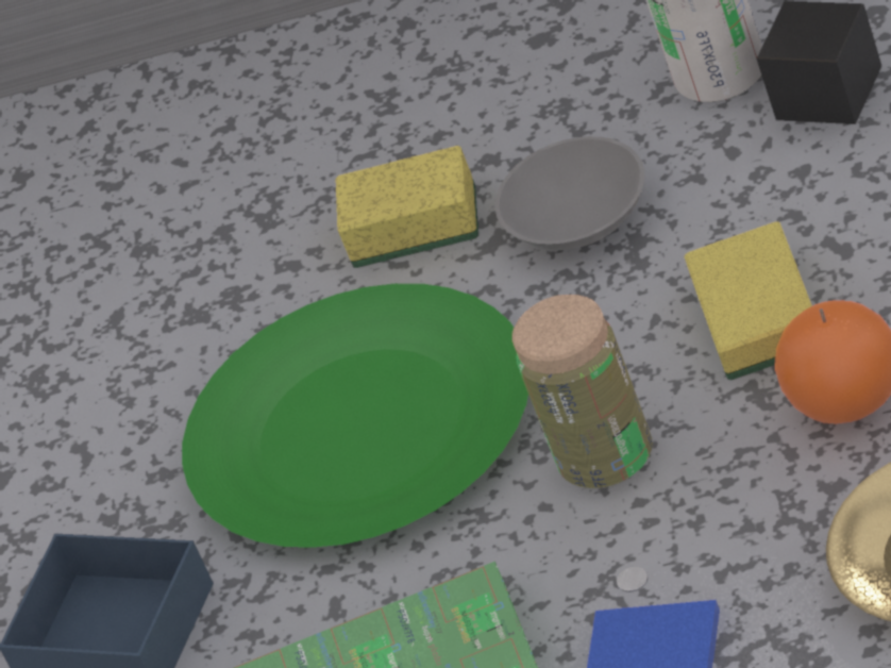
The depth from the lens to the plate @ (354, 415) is 2.98m.
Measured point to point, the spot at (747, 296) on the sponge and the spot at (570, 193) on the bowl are 0.21m apart.
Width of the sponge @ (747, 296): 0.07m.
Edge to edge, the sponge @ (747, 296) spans 0.07m.
